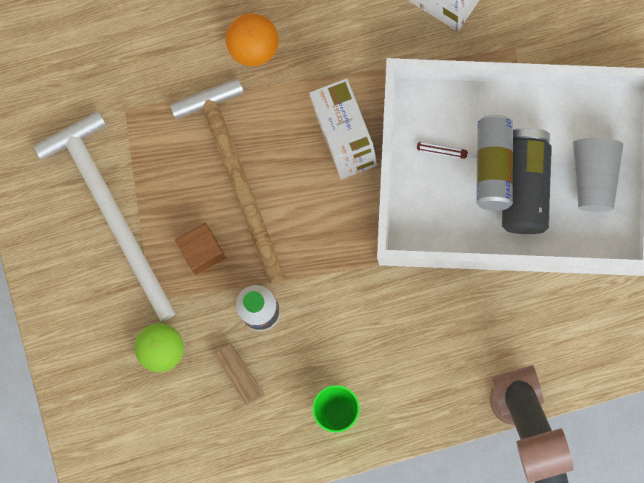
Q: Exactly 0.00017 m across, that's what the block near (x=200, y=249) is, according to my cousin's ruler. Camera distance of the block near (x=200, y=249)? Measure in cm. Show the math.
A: 0.00017 m can't be right, so I'll go by the picture.
Actual span ≈ 5.1 cm
Edges: (185, 257), (215, 240)
Span in pixels = √((215 − 185)² + (257 − 240)²) = 34 px
Focal length ≈ 2090 px
Depth = focal length × actual span / span in pixels = 2090 × 5.1 / 34 = 313.5 cm
